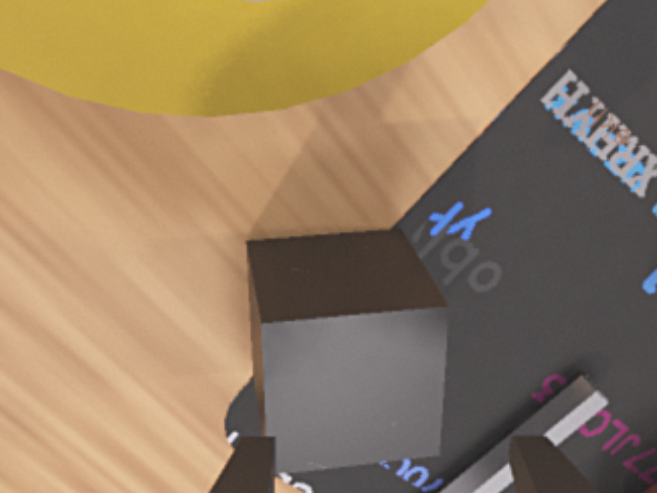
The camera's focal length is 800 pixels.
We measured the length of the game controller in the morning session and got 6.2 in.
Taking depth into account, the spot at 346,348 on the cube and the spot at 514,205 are 2 in apart.
